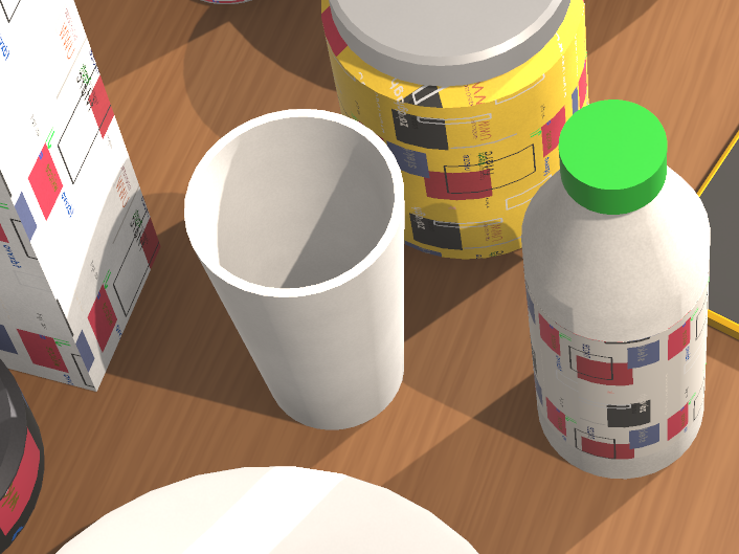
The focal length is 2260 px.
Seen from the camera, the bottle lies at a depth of 64.8 cm.
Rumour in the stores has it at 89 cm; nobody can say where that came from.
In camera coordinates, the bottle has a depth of 64.8 cm.
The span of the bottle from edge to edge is 5.3 cm.
